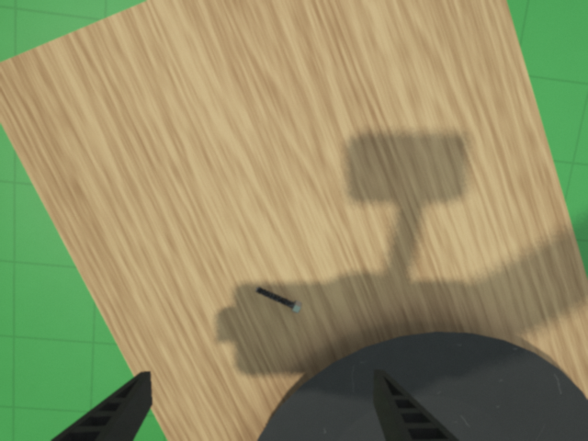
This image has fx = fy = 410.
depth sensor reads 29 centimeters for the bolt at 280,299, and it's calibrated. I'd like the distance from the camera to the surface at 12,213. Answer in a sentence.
That's 27.9 centimeters.

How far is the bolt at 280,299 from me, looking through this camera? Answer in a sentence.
It's 29 centimeters.

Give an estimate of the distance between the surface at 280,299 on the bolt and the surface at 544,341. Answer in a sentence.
It comes to 20.8 centimeters.

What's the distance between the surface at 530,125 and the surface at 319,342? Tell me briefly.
21.8 centimeters

